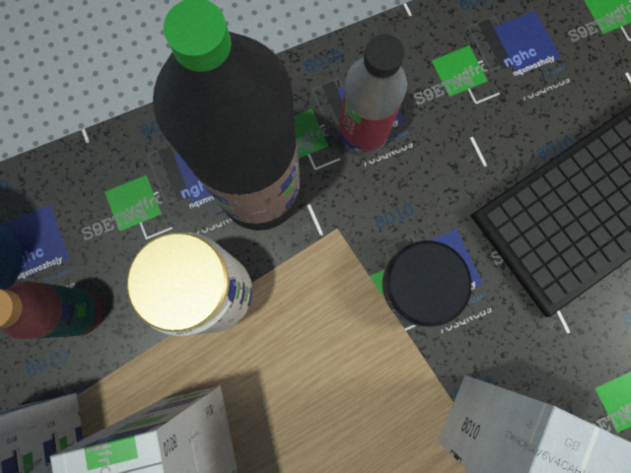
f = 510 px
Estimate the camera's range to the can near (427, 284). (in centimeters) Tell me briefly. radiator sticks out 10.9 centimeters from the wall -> Depth: 50.1 centimeters.
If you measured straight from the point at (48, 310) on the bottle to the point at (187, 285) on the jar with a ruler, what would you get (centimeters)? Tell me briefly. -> 13.2 centimeters
